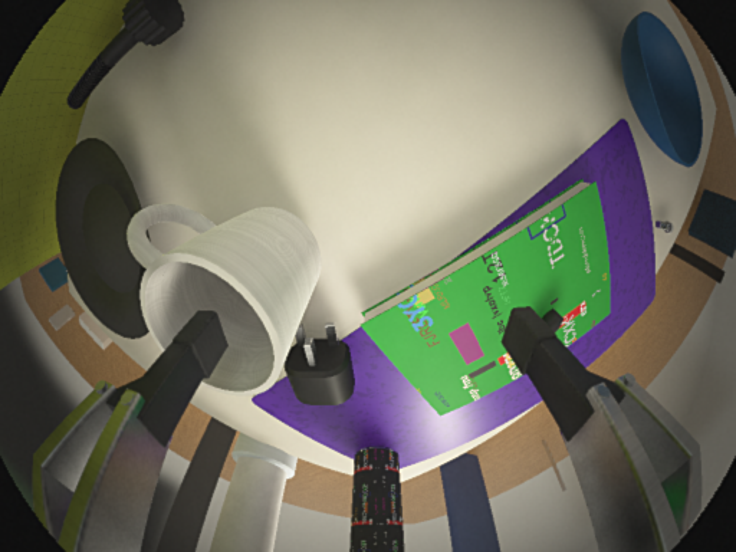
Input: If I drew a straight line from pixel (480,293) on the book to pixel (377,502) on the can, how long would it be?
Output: 21.9cm
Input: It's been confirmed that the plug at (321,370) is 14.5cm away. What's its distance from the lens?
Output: 14.5cm
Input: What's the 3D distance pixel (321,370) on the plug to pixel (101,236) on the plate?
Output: 23.5cm
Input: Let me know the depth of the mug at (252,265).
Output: 8.1cm
